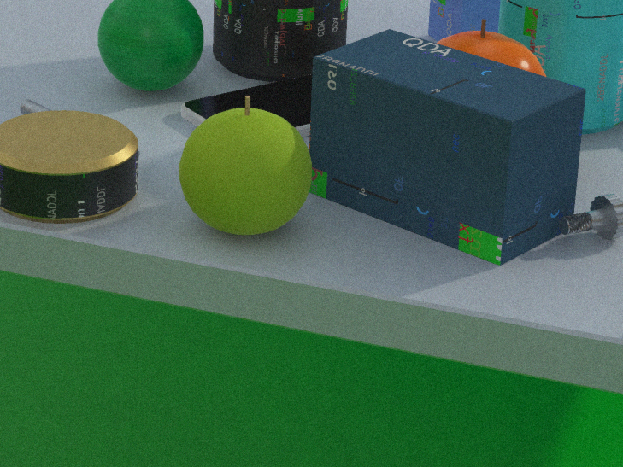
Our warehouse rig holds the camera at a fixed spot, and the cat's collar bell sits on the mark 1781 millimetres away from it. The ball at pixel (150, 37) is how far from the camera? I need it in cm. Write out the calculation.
True size ≈ 6.5 cm
Endpoints: (113, 74), (188, 0)
Size in the image = √((188 - 113)² + (74 - 0)²) = 105 px
Focal length ≈ 2010 px
Depth = focal length · true size / size in the image = 2010 · 6.5 / 105 = 124.4 cm
